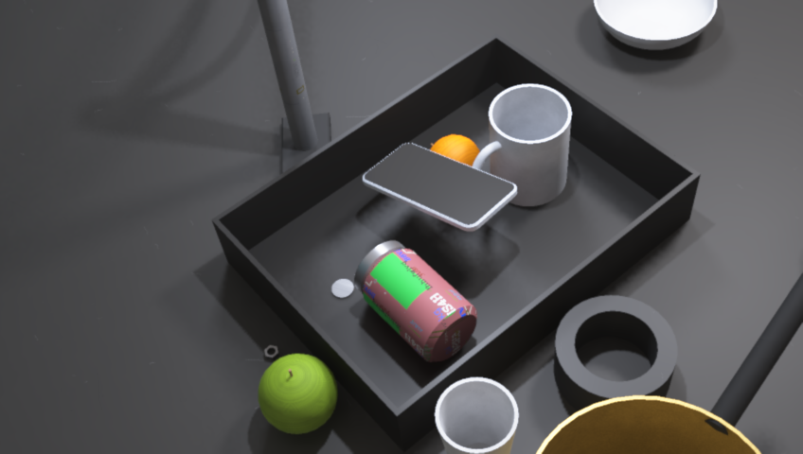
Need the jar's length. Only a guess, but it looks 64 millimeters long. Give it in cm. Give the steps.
Depth ≈ 96.3 cm
Edge pixels: (368, 253), (462, 346)
Span in the image = √((462 − 368)² + (346 − 253)²) = 132 px
Focal length ≈ 980 px
Physical span = depth × span in the image / focal length = 96.3 × 132 / 980 = 13.0 cm
